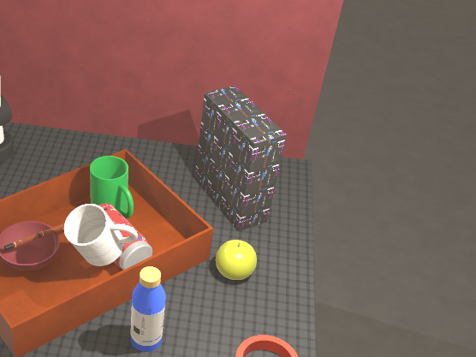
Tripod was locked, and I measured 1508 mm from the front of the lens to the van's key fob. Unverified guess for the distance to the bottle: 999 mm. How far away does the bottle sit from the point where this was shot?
Roughly 991 mm.

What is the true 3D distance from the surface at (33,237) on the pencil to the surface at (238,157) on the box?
Just about 376 mm.

